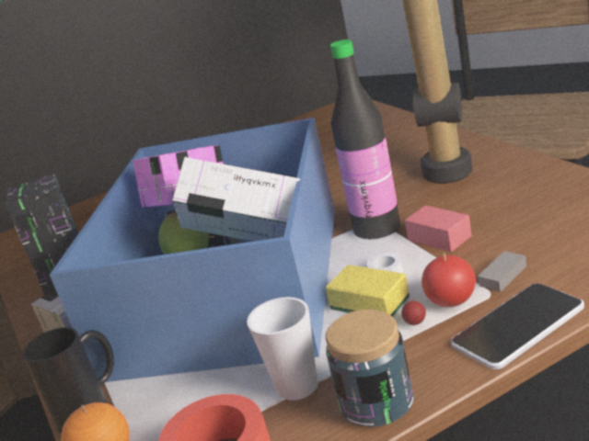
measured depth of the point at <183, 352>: 0.965 m
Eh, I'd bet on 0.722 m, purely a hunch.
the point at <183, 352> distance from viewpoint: 0.965 m
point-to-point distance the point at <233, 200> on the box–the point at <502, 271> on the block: 0.363 m
